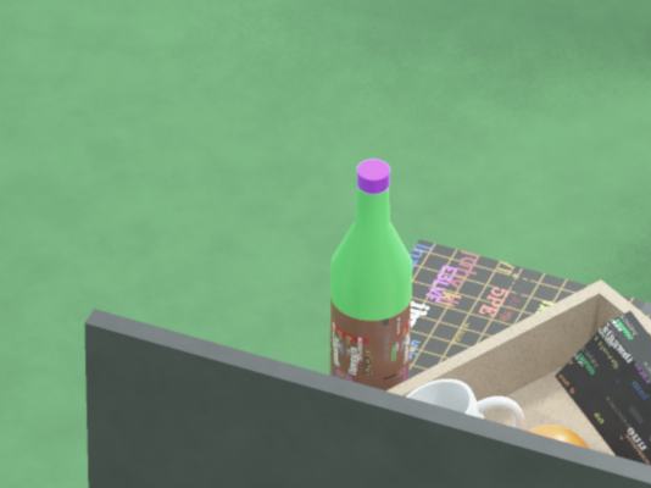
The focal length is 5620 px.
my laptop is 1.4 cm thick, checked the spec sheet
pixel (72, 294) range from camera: 658 cm
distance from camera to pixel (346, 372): 531 cm
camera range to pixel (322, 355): 650 cm
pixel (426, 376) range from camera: 531 cm
